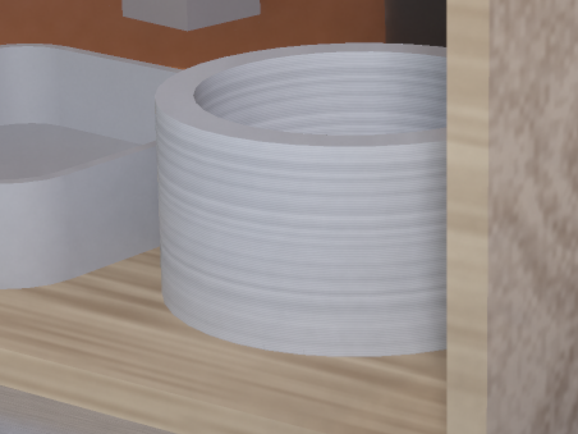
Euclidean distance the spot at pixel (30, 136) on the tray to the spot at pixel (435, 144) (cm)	20.6
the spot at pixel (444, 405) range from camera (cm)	48.7
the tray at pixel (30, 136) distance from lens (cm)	67.8
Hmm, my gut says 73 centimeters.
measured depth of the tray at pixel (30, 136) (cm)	67.8
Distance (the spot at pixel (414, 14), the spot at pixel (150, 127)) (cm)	11.3
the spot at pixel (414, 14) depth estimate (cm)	73.5
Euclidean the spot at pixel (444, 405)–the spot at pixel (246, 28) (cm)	32.8
